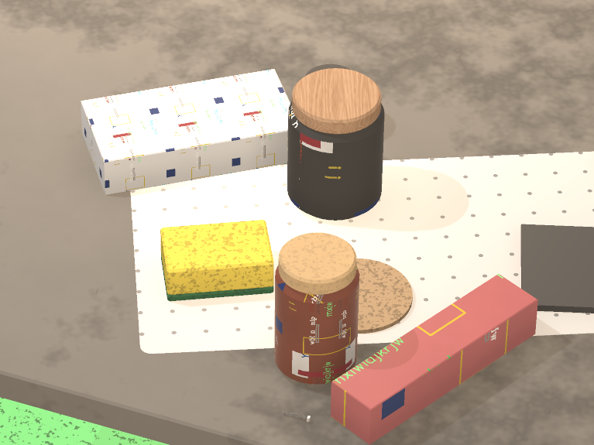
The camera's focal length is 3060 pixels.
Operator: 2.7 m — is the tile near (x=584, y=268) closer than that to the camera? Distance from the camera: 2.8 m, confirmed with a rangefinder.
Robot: No
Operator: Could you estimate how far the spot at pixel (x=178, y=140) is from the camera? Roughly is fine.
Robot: 2.9 m
